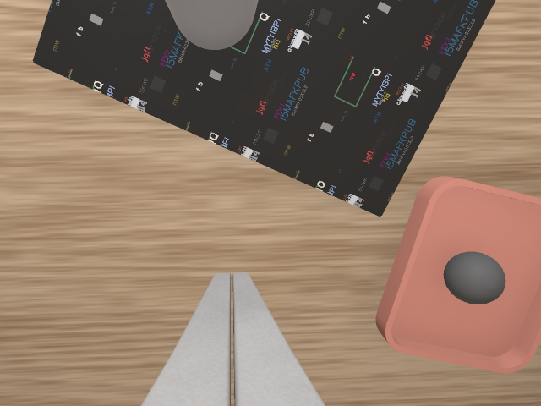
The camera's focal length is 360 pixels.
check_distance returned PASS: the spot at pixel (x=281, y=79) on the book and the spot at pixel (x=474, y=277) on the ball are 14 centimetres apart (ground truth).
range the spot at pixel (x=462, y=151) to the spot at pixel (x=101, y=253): 21 centimetres
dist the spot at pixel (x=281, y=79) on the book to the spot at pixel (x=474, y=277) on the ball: 14 centimetres
